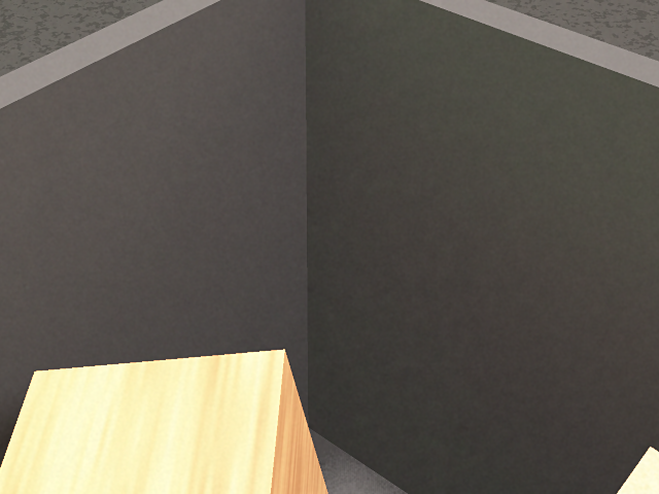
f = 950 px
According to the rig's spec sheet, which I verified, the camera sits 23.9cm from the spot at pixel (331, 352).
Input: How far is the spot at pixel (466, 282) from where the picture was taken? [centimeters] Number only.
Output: 19.3
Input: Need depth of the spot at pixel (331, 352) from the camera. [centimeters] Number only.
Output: 23.9
